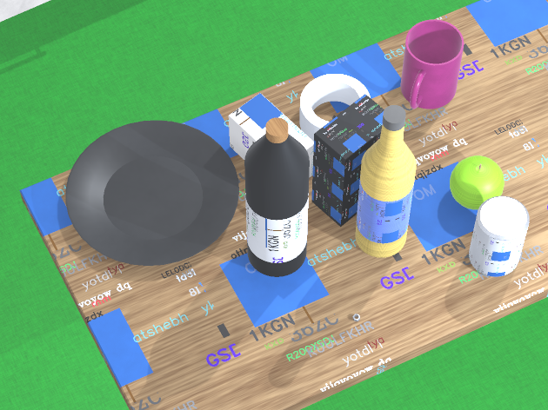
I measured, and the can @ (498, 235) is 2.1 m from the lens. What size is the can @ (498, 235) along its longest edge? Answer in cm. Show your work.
Depth ≈ 210.0 cm (as stated)
Edge pixels: (488, 276), (508, 196)
Size in the image = sqrt((508 - 488)^2 + (276 - 196)^2) = 82 px
Focal length ≈ 1530 px
True size = depth * size in the image / focal length = 210.0 * 82 / 1530 = 11.3 cm
